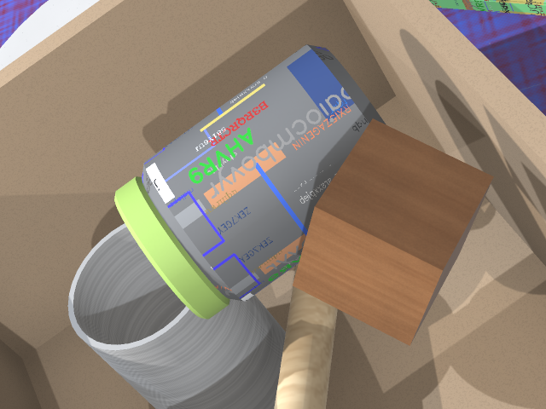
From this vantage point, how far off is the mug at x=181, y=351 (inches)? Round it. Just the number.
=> 24
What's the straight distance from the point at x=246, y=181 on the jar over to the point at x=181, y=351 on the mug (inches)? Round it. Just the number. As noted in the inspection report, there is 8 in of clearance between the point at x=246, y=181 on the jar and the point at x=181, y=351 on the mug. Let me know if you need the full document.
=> 8
